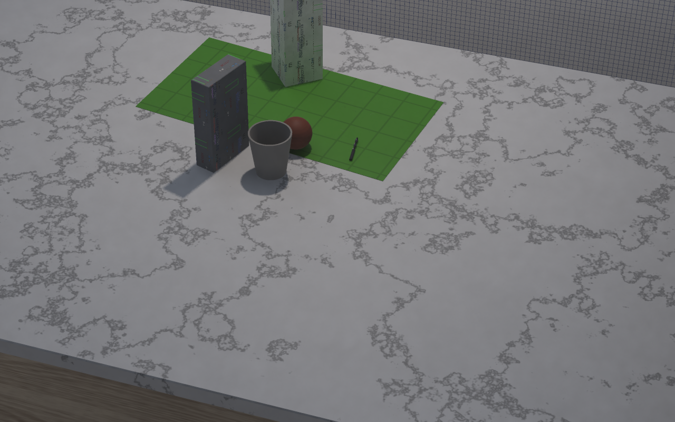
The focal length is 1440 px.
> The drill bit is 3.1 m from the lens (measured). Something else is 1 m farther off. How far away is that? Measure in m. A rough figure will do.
4.1 m.
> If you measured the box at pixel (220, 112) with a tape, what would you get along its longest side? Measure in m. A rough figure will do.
0.2 m.
